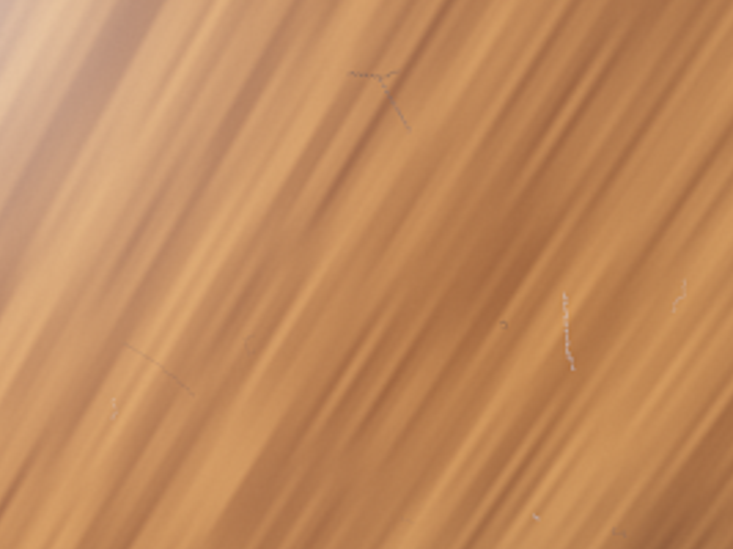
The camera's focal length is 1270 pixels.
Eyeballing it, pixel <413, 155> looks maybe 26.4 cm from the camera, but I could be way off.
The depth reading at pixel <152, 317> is 22.3 cm.
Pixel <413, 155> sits 21.7 cm from the camera.
